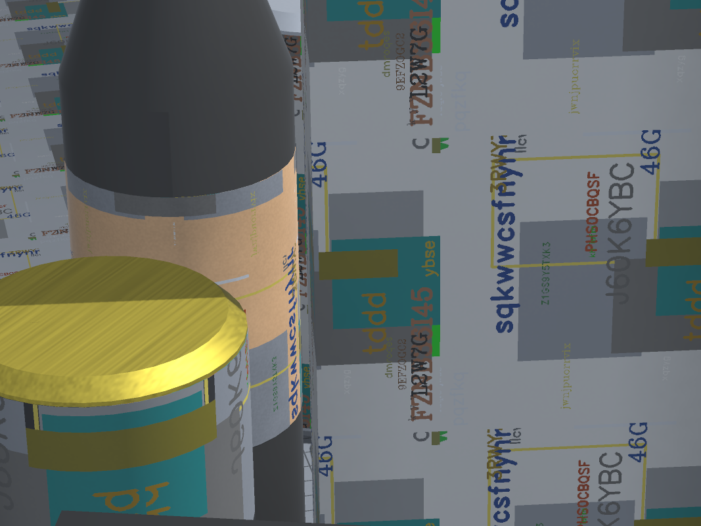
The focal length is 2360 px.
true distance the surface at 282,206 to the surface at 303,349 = 9 centimeters
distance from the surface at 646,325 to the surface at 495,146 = 6 centimeters
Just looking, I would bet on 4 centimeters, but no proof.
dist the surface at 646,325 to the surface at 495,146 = 6 centimeters
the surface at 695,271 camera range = 54 centimeters
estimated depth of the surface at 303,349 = 69 centimeters
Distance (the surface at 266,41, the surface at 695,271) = 12 centimeters
